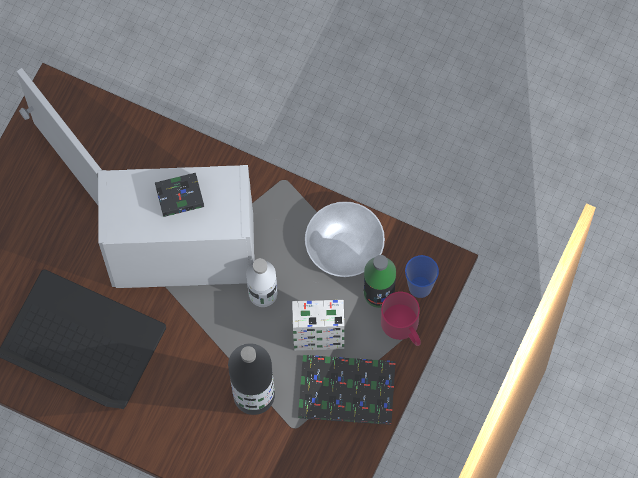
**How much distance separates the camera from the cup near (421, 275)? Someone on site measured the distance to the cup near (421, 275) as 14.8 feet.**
14.8 feet

